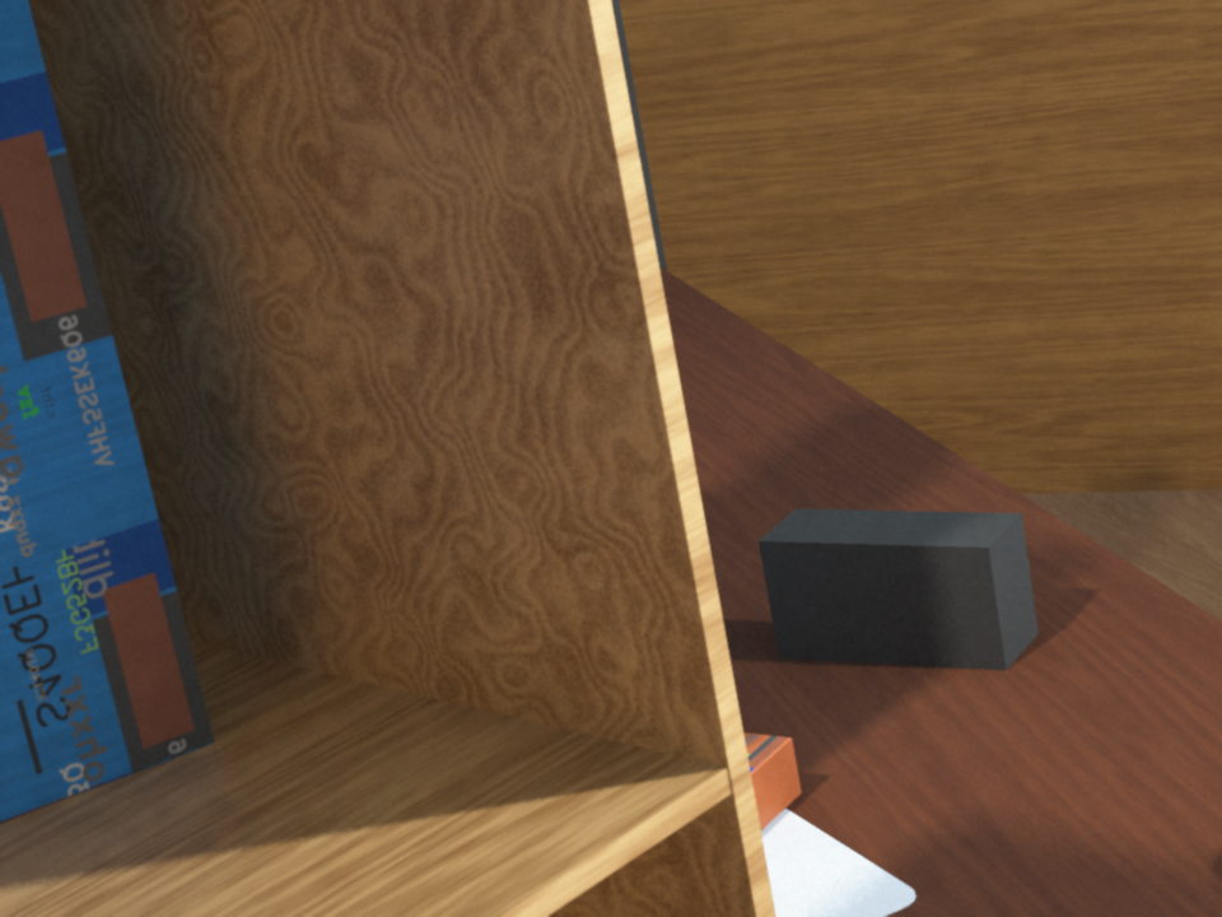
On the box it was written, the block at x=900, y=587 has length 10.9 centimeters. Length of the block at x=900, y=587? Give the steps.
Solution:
Physical size ≈ 10.9 cm (given)
So the length is 10.9 cm.
